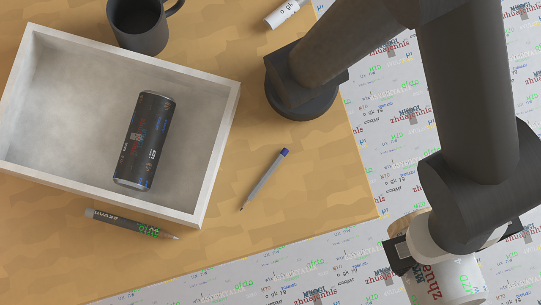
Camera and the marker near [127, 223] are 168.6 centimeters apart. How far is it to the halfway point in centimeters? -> Going by the figure you gave, it's 84.3 centimeters.
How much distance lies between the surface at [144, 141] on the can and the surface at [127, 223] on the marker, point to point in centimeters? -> It comes to 16.1 centimeters.
